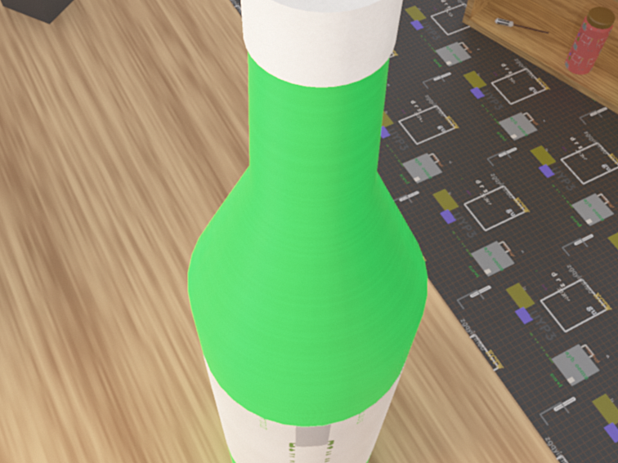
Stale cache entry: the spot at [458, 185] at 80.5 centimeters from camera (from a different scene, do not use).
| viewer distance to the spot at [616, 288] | 133.2 centimeters |
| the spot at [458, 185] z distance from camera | 145.5 centimeters |
